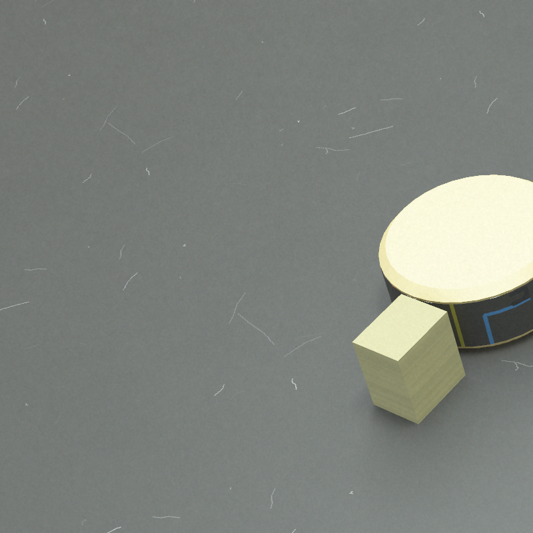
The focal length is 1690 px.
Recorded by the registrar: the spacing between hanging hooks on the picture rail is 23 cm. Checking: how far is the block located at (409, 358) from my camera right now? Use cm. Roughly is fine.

It's roughly 69 cm from the lens.

